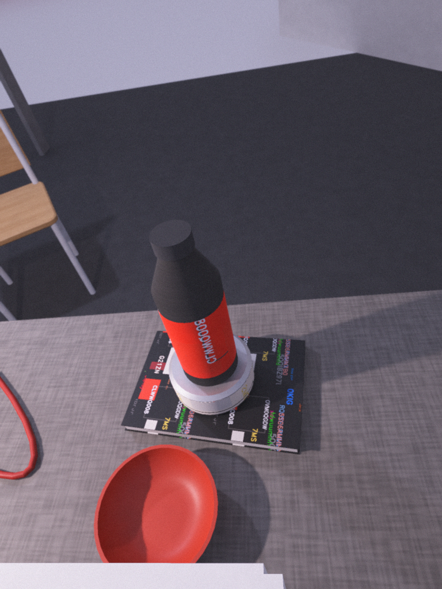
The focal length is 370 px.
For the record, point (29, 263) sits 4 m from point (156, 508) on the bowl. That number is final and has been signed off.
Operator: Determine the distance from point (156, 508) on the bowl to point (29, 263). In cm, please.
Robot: 400 centimetres.
